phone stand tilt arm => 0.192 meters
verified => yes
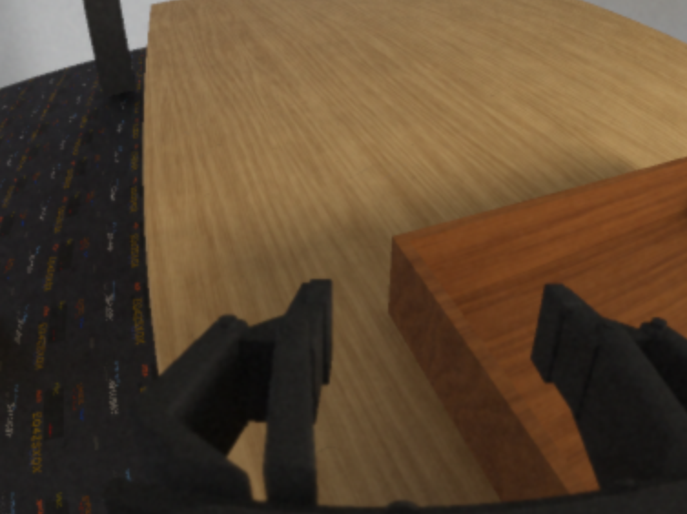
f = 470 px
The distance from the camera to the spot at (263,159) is 0.35 meters.
